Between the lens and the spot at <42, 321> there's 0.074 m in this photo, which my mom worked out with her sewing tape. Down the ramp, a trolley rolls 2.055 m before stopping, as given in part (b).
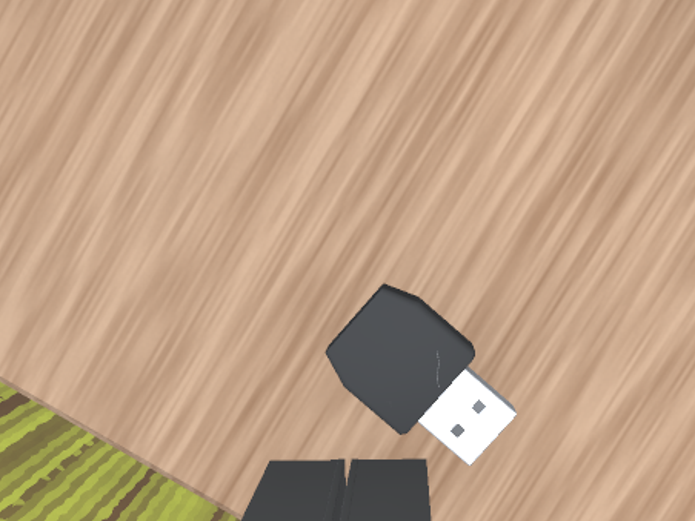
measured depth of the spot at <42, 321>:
0.074 m
